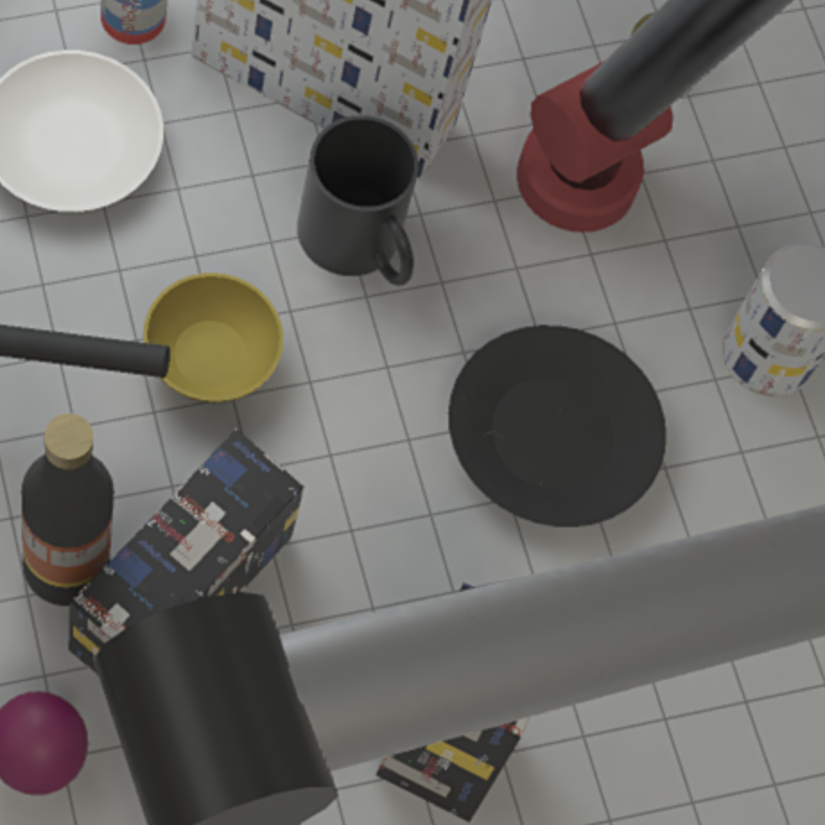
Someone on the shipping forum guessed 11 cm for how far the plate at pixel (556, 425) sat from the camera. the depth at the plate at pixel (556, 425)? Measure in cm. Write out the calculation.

Physical size ≈ 15.3 cm
Opposite edges: (479, 348), (634, 503)
Size in the image = sqrt((634 - 479)^2 + (503 - 348)^2) = 219 px
Focal length ≈ 2480 px
Distance from the camera = focal length * physical size / size in the image = 2480 * 15.3 / 219 = 173.3 cm
